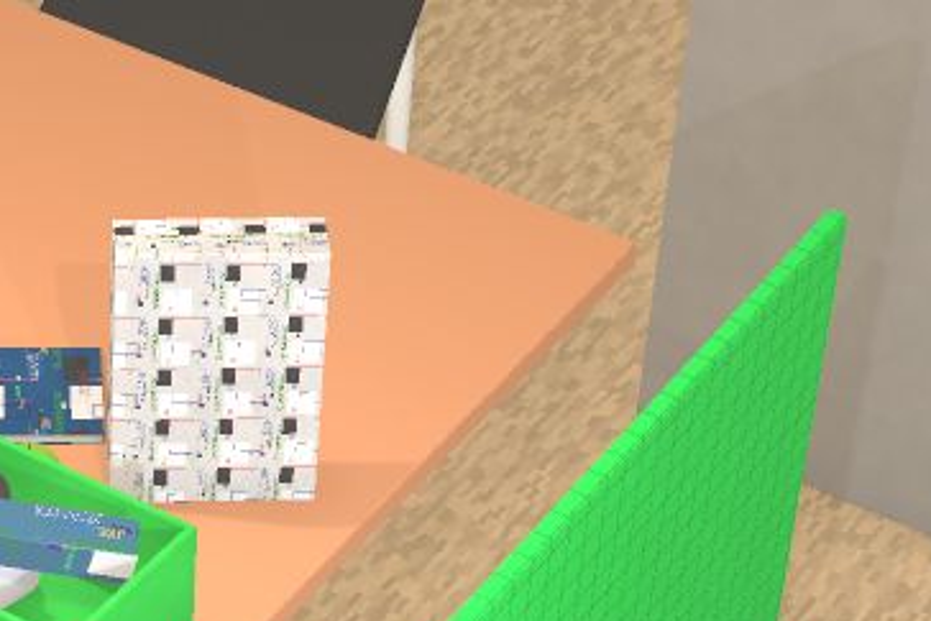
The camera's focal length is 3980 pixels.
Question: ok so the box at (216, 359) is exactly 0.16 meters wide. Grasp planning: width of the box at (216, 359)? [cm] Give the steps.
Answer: True span ≈ 16.0 cm, as given
There's nothing to calculate: the width is 16.0 cm.
